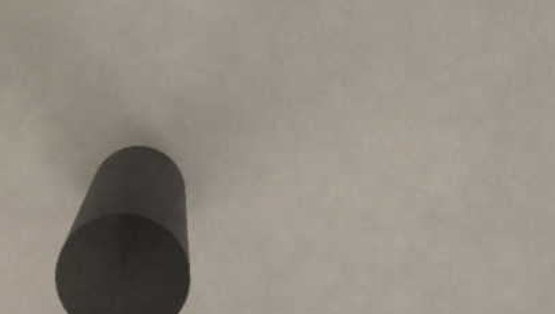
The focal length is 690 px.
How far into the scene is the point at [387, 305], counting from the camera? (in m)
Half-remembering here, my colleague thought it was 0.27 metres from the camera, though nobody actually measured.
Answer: 0.245
